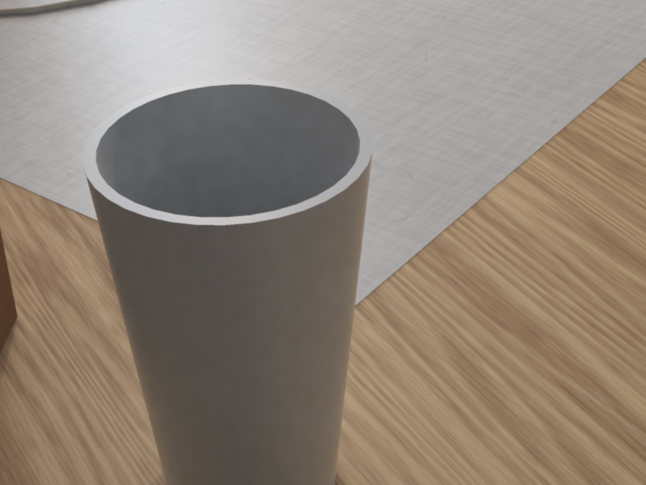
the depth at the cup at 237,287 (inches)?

11 inches.

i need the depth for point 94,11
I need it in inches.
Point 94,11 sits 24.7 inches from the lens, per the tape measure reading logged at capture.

The answer is 24.7 inches.

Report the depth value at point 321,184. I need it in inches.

12.8 inches.

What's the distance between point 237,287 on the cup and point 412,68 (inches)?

Straight line: 12.1 inches.

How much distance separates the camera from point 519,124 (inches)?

20.6 inches.

